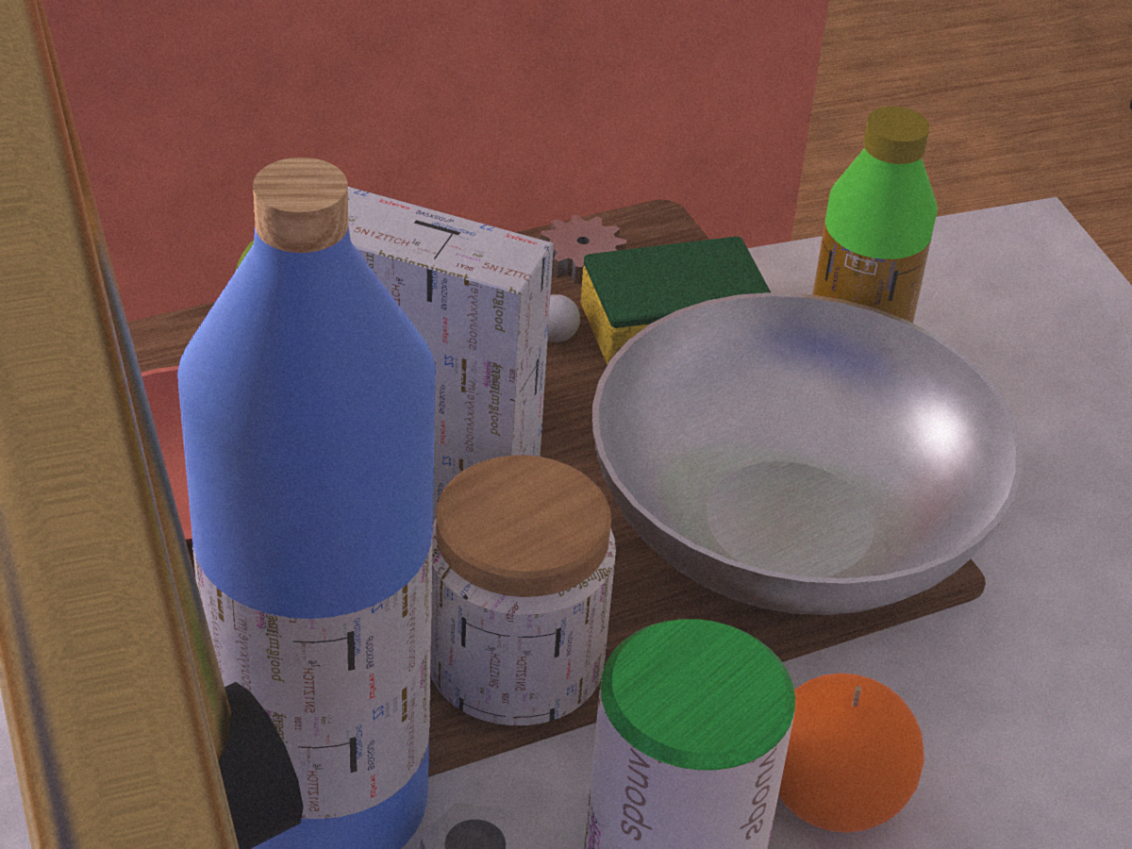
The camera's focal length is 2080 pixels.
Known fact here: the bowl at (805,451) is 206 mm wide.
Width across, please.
206 mm.
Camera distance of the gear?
Approximately 1203 mm.
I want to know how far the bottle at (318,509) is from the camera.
Approximately 736 mm.
